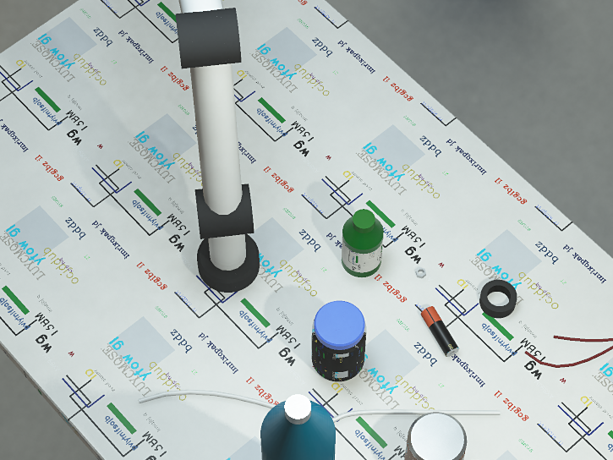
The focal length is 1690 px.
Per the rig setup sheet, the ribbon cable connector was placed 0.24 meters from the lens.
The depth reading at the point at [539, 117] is 3.46 meters.
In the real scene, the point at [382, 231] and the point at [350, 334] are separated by 0.18 meters, point to point.
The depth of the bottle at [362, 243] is 2.27 meters.
